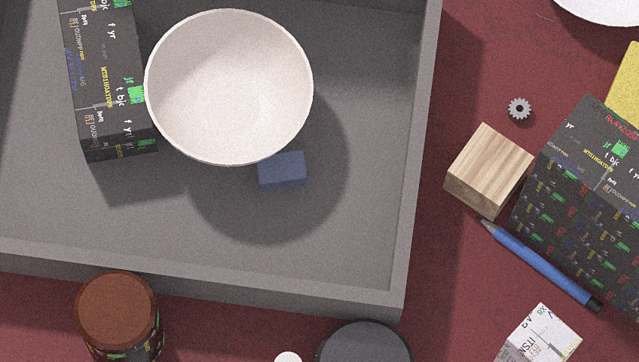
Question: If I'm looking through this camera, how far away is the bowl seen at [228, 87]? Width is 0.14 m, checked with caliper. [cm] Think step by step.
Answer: Actual size ≈ 14.0 cm (your figure)
Opposite edges: (170, 28), (285, 144)
Size in pixels = √((285 − 170)² + (144 − 28)²) = 163 px
Focal length ≈ 1900 px
Depth = focal length × actual size / size in pixels = 1900 × 14.0 / 163 = 163.2 cm
